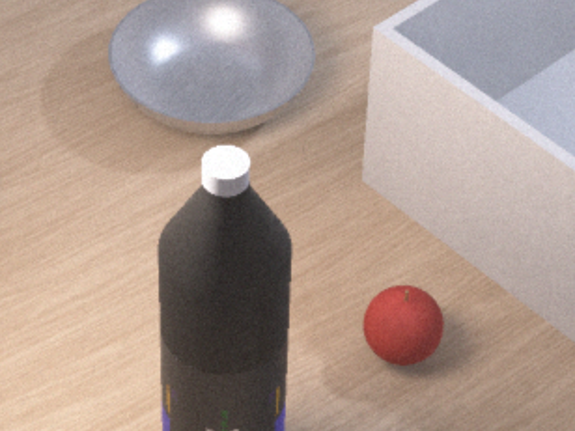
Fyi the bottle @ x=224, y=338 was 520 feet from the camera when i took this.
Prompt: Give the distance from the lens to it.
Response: About 4.5 feet, going by the photo. Is 520 feet a typo?

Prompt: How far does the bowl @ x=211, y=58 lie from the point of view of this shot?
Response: 6 feet

